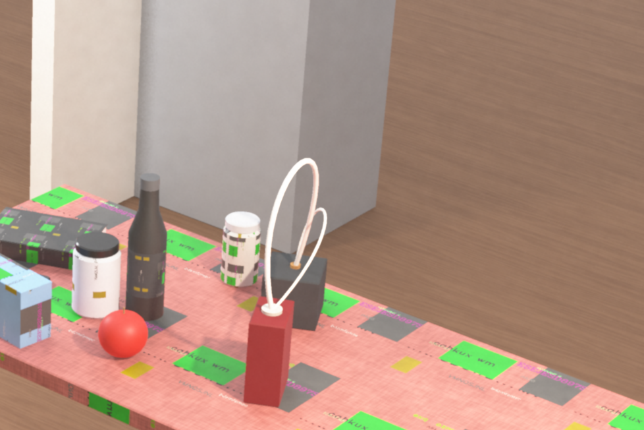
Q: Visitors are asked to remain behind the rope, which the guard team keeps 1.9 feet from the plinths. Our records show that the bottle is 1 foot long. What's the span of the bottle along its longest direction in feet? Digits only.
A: 1
